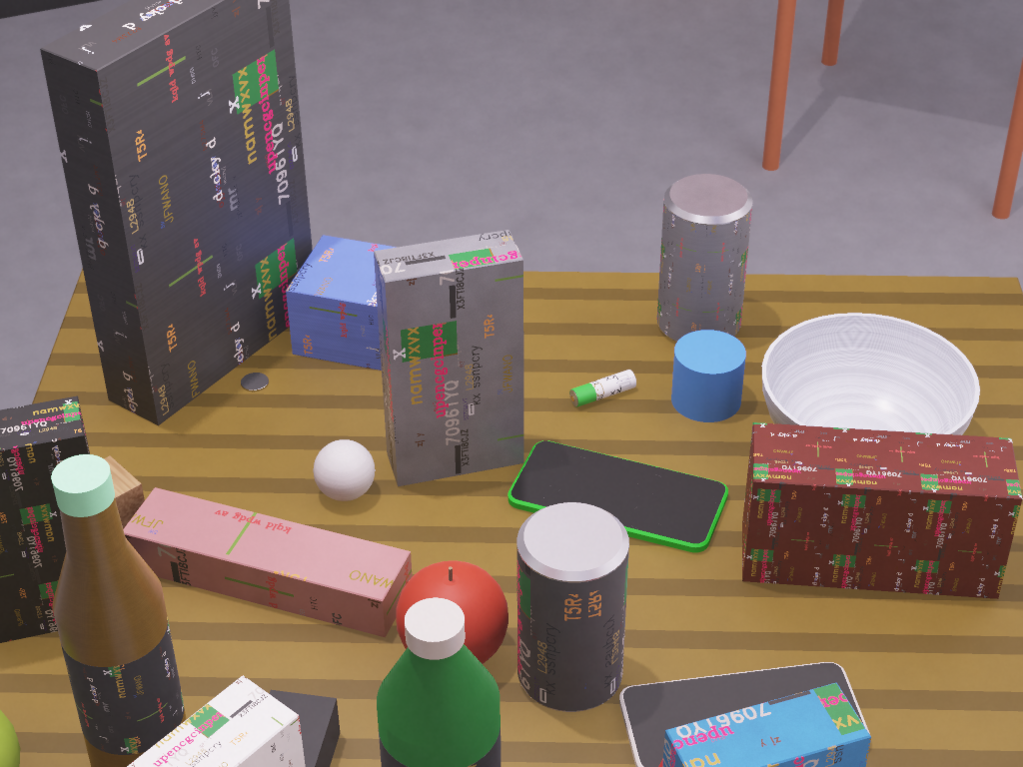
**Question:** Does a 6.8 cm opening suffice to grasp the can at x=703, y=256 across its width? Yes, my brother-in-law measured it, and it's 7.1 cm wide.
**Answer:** no

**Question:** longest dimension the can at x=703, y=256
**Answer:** 13 cm

